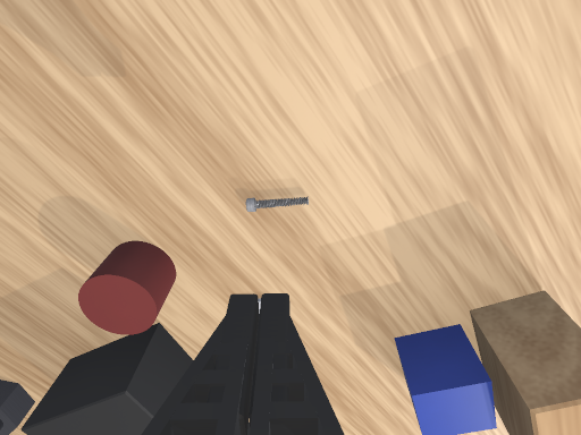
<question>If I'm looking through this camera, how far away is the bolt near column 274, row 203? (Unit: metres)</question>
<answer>Roughly 0.158 m from the viewpoint.</answer>
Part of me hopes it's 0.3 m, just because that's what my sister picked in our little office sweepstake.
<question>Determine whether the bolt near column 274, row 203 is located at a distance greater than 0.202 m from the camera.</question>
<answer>No.</answer>
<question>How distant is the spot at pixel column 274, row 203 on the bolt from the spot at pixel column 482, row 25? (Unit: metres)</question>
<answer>About 0.103 m.</answer>
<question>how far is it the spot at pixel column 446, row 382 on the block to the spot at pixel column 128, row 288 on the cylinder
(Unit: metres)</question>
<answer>Around 0.151 m.</answer>
